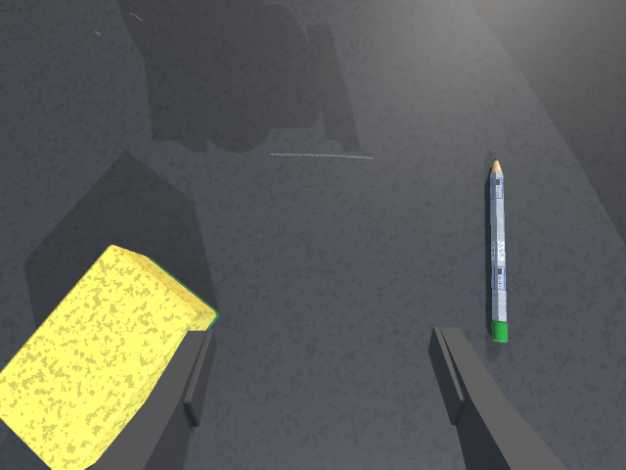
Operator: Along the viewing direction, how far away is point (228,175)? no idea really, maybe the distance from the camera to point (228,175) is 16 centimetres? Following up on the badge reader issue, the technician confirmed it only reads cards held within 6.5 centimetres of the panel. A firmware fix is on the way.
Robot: Around 22.3 centimetres.
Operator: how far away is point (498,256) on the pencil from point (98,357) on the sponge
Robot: Around 20.8 centimetres.
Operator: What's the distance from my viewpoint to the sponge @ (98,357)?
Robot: Around 16.1 centimetres.
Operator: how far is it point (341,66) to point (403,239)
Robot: Around 12.4 centimetres.
